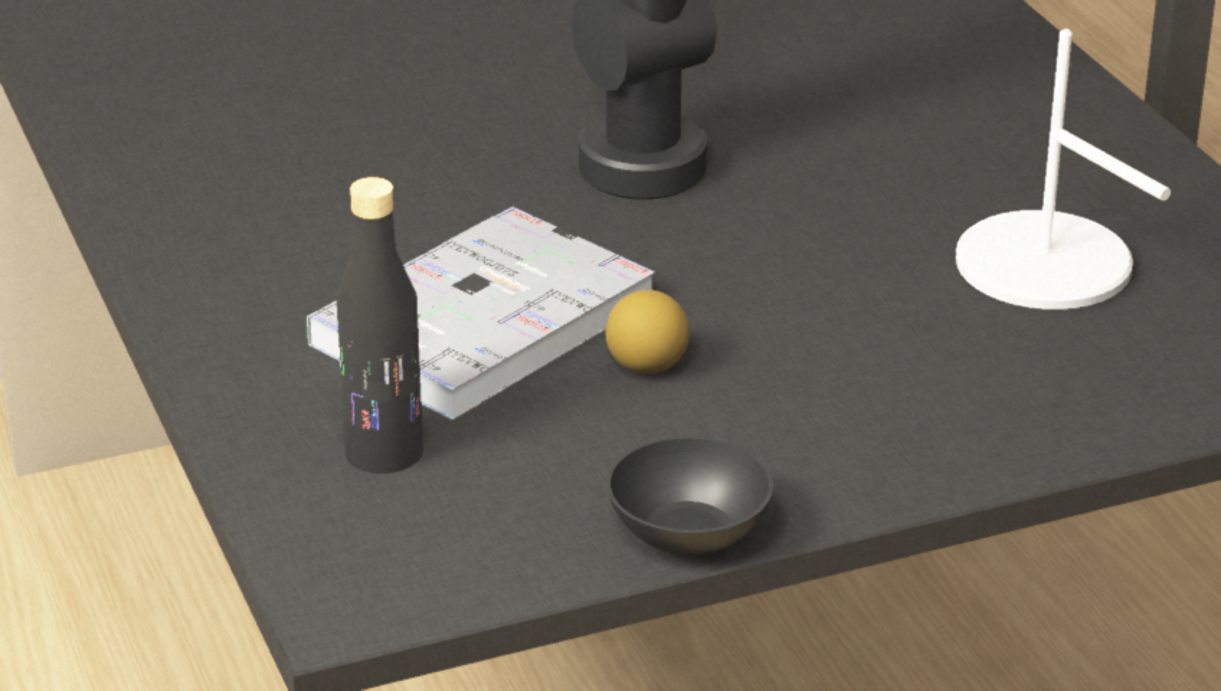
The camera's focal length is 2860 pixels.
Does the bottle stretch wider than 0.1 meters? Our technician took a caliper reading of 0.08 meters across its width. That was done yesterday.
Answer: no
